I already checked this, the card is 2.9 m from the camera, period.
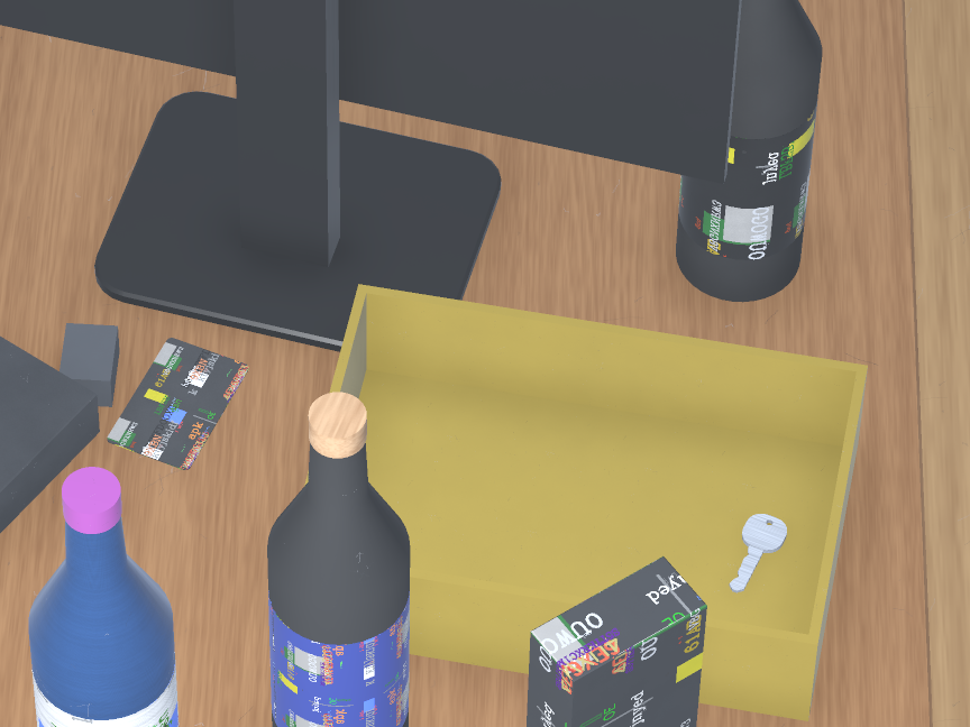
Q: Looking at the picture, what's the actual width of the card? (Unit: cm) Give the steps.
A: Distance = 290.0 cm (from the question)
Opposite edges: (141, 381), (214, 425)
Span in pixels = sqrt((214 - 141)^2 + (425 - 381)^2) = 85 px
Focal length ≈ 4910 px
Real span = distance * span in pixels / focal length = 290.0 * 85 / 4910 = 5.0 cm
